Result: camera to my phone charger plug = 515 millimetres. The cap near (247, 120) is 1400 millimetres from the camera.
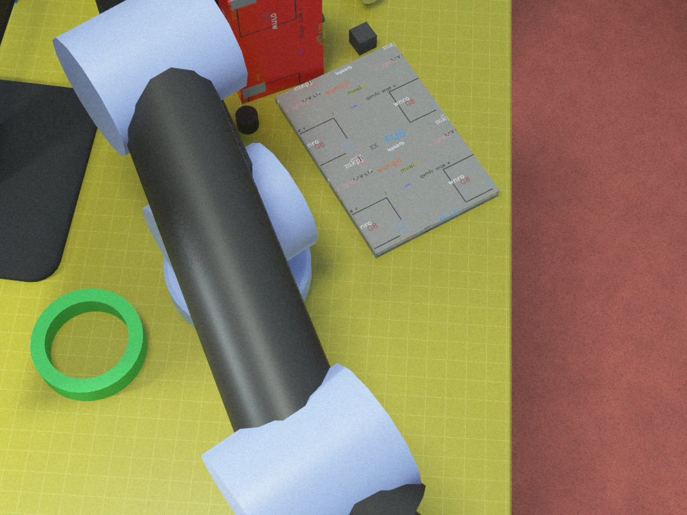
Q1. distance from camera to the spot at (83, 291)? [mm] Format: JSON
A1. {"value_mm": 1288}

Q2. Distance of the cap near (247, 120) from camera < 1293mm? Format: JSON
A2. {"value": false}

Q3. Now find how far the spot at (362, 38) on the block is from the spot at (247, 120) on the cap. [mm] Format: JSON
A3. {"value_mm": 195}

